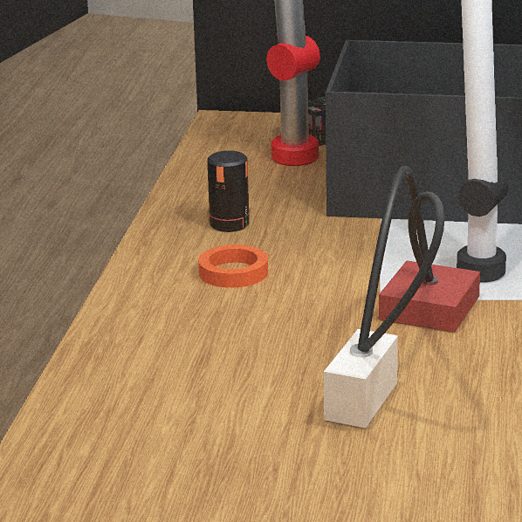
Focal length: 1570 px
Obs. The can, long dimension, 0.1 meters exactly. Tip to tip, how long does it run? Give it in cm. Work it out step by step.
Actual size ≈ 10.0 cm (given)
There's nothing to calculate: the length is 10.0 cm.
